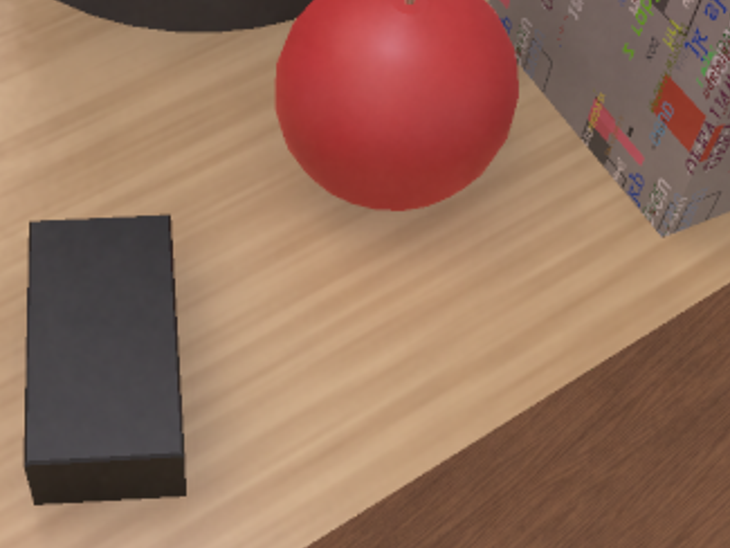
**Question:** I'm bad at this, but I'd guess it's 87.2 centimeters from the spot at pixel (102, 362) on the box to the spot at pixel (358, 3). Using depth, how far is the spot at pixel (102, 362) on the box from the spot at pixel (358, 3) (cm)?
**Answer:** 11.7 centimeters

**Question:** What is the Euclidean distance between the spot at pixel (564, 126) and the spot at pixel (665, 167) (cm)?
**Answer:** 4.6 centimeters

